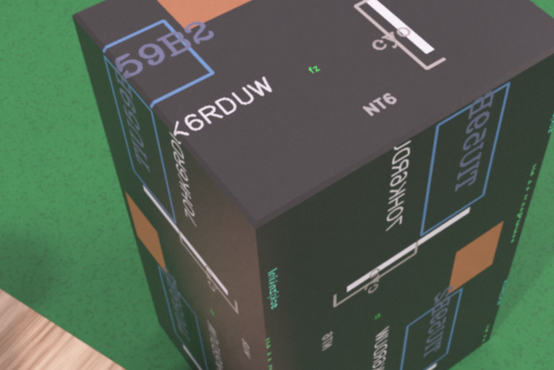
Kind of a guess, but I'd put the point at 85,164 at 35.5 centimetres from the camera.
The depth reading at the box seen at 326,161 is 15.7 centimetres.
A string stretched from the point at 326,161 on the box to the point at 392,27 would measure 3.7 centimetres.
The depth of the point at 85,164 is 32.3 centimetres.
